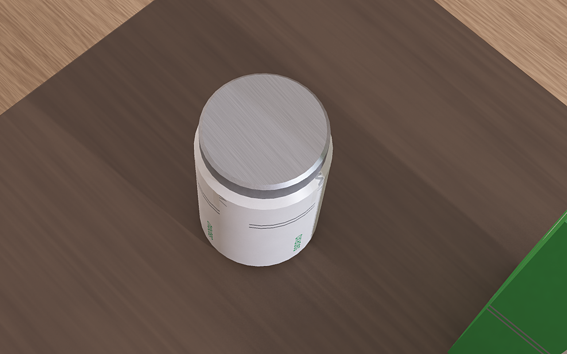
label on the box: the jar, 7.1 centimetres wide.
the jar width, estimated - 7.1 centimetres.
